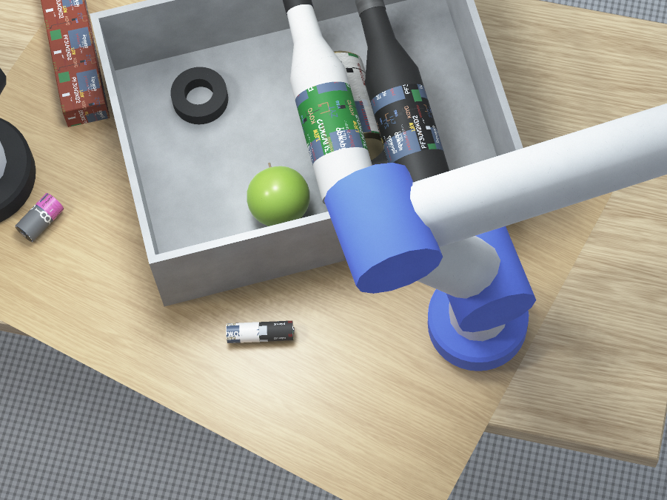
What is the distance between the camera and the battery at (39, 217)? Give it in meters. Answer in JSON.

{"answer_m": 1.96}

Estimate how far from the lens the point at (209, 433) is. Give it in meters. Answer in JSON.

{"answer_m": 2.63}

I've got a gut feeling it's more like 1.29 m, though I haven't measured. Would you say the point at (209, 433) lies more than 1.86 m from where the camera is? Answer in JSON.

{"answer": true}

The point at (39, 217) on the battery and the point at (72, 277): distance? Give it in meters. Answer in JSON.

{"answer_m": 0.07}

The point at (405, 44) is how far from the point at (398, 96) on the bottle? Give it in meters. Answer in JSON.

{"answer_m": 0.16}

